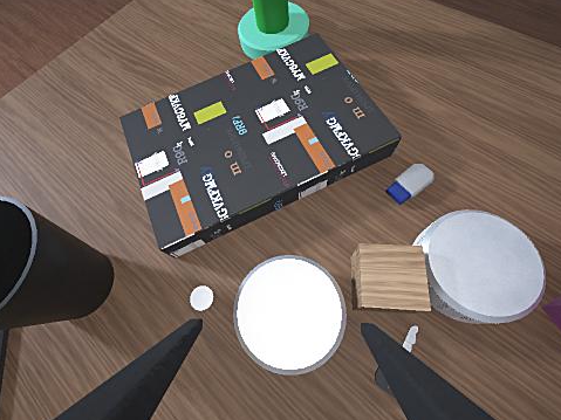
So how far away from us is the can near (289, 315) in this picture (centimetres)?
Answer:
Roughly 20.9 cm from the viewpoint.
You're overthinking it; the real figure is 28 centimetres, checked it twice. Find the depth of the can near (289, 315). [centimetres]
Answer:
It's 28 cm, as stated.
